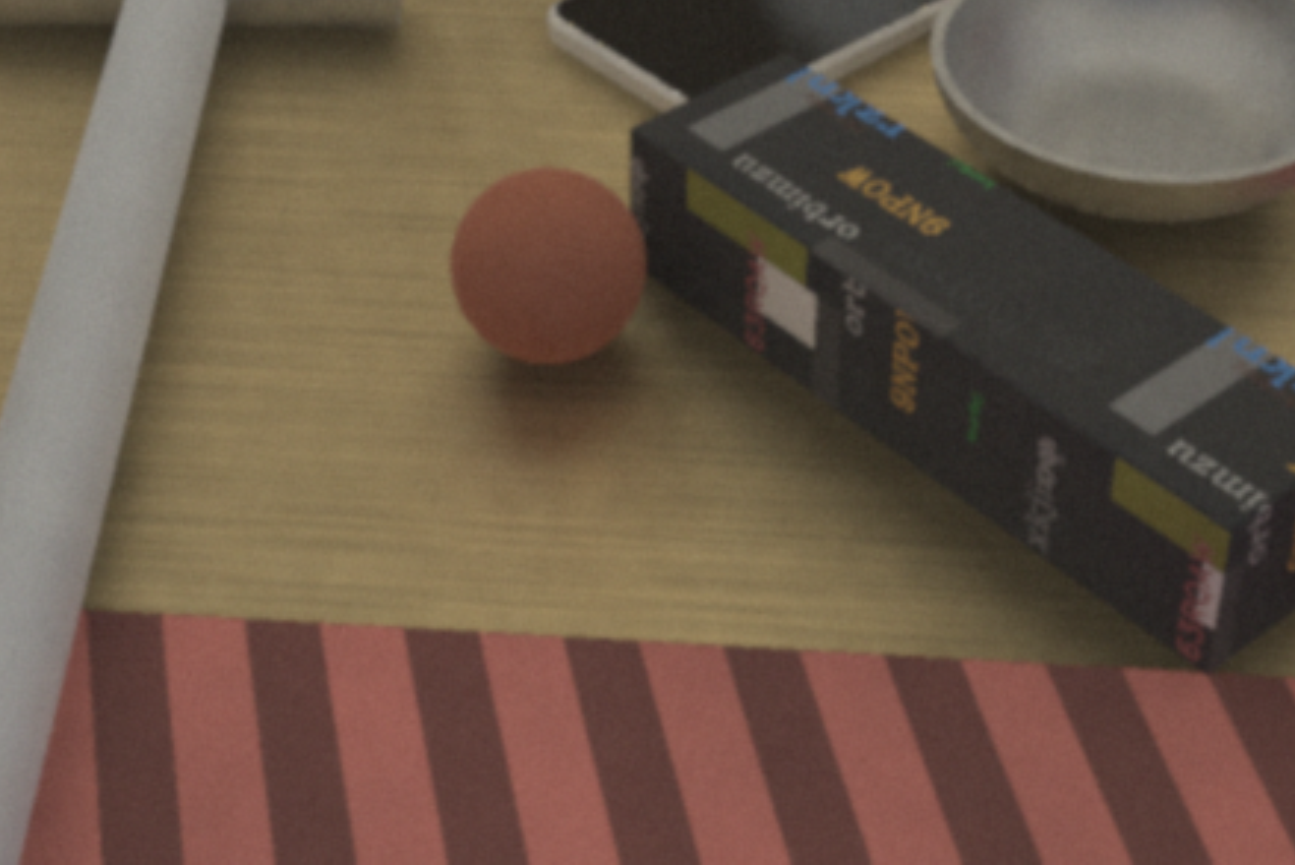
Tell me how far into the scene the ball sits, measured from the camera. 59.5 cm
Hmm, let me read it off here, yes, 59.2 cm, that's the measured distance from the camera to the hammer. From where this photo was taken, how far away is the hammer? 59.2 cm
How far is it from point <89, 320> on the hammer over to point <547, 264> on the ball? 9.6 cm
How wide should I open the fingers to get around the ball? 4.1 cm
